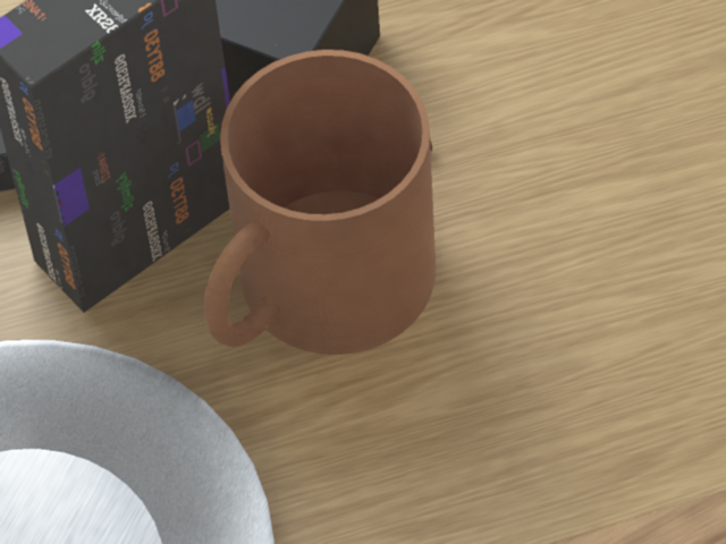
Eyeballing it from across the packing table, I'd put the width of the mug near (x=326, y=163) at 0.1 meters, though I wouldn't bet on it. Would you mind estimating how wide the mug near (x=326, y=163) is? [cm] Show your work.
Distance ≈ 123.6 cm
Endpoints: (228, 193), (432, 210)
Apparent span = sqrt((432 - 228)^2 + (210 - 193)^2) = 205 px
Focal length ≈ 2940 px
True span = distance * apparent span / focal length = 123.6 * 205 / 2940 = 8.6 cm
